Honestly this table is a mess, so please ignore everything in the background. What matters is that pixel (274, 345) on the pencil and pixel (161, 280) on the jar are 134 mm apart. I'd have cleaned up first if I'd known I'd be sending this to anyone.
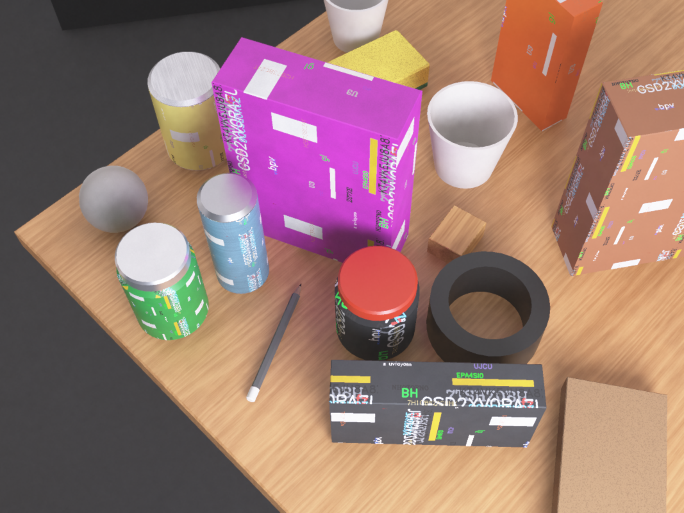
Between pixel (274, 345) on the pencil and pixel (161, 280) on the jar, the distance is 134 mm.
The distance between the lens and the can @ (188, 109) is 845 mm.
